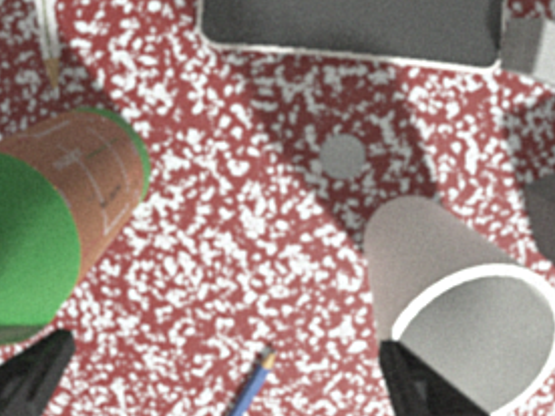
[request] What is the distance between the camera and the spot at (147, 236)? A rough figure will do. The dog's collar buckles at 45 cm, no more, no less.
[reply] 27 cm
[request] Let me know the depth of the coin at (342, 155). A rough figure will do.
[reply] 25 cm
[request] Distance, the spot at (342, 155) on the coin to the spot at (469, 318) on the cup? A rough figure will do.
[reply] 10 cm
